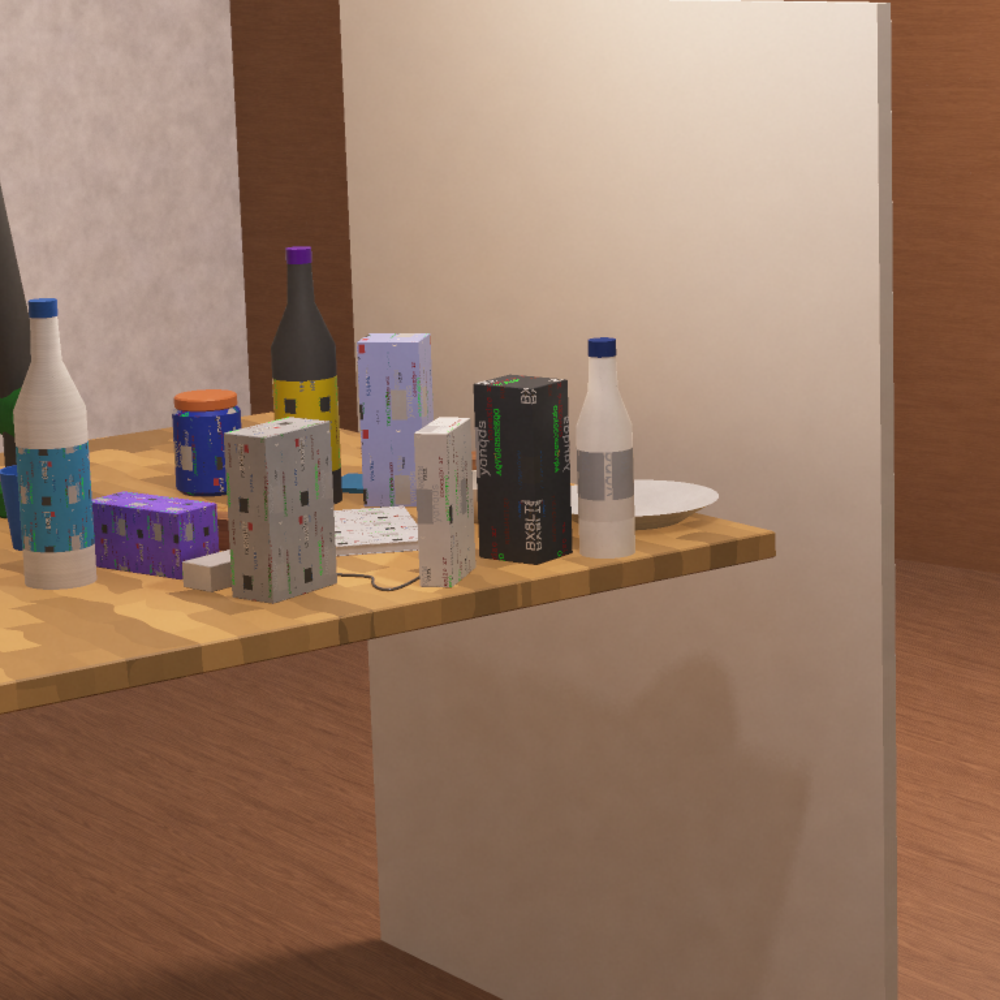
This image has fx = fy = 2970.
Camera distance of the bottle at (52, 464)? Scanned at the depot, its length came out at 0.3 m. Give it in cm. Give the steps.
True size = 30.0 cm (your figure)
Opposite edges: (42, 298), (61, 589)
Size in the image = sqrt((61 - 42)^2 + (589 - 298)^2) = 292 px
Depth = focal length * true size / size in the image = 2970 * 30.0 / 292 = 305.1 cm
